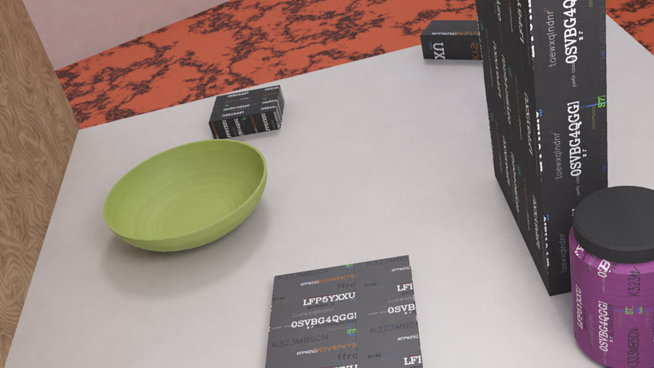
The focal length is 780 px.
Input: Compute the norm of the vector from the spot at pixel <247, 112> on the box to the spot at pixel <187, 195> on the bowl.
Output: ~148 mm
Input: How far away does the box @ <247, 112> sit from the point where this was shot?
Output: ~987 mm
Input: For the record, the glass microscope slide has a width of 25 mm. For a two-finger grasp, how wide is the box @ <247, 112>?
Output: ~96 mm
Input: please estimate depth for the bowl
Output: ~901 mm
